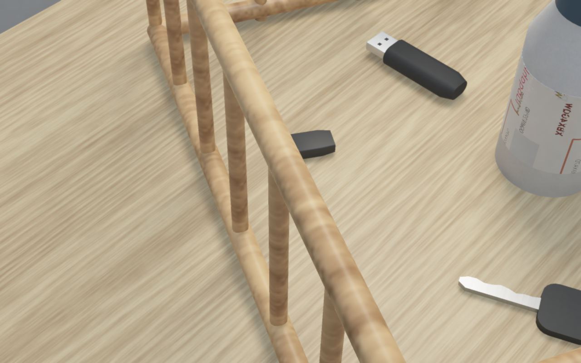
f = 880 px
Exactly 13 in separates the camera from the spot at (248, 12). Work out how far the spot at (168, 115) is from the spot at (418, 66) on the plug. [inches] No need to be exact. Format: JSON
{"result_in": 4}
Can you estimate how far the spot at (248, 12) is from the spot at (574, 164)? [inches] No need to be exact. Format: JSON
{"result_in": 5}
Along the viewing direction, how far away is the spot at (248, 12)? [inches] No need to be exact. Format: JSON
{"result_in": 13}
